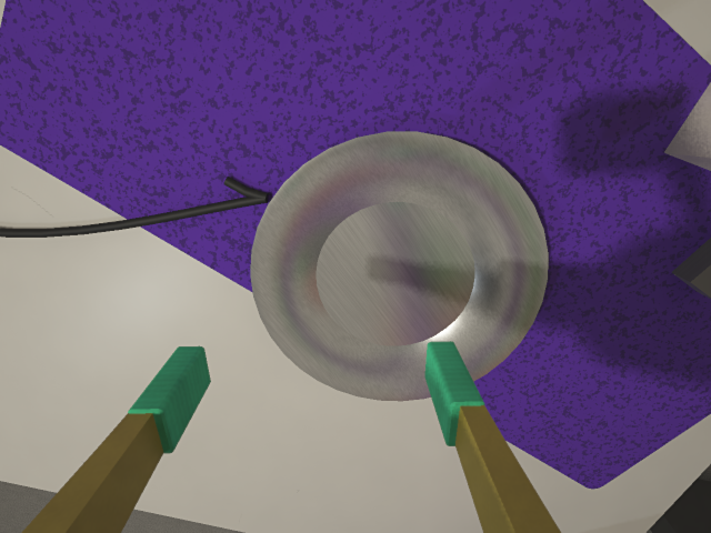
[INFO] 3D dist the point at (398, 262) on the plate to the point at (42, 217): 22 centimeters
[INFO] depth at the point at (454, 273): 21 centimeters
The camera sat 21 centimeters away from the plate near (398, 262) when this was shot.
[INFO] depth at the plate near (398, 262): 21 centimeters
